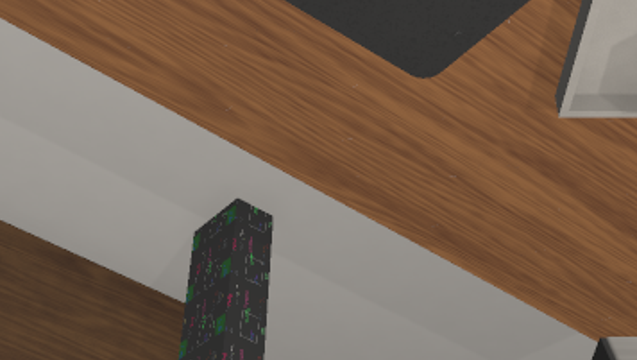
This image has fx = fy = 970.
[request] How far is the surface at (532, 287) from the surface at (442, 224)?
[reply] Just about 10.2 cm.
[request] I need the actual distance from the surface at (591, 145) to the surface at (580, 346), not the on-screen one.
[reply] I get 198.7 cm.
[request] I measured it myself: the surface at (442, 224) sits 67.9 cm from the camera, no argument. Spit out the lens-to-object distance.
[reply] 67.9 cm from the camera.
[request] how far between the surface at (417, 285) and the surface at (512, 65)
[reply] I get 177.4 cm.
